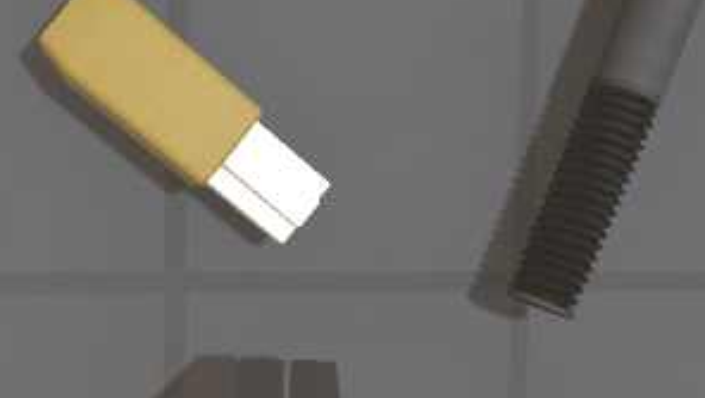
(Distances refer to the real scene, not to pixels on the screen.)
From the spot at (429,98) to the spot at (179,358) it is 59 mm.
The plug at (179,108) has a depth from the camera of 133 mm.
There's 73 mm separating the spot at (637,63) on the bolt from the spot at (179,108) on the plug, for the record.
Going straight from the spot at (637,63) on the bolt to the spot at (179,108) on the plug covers 73 mm.
